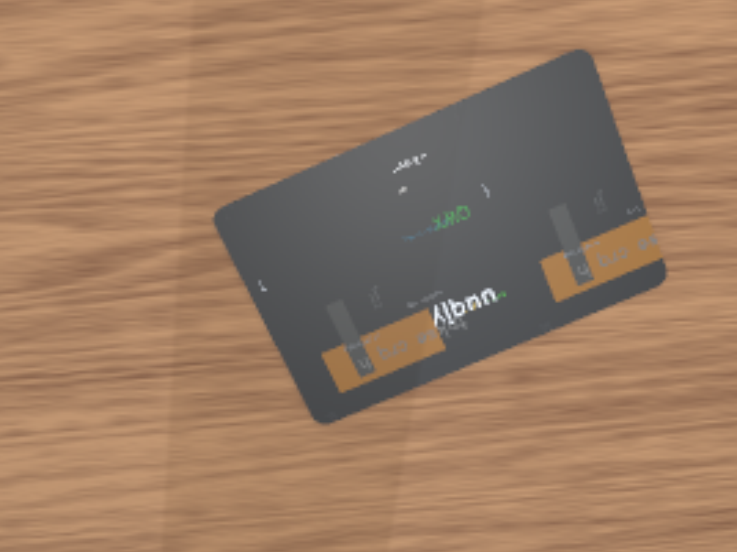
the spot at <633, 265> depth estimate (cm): 17
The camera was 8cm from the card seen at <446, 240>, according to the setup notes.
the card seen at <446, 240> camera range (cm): 8
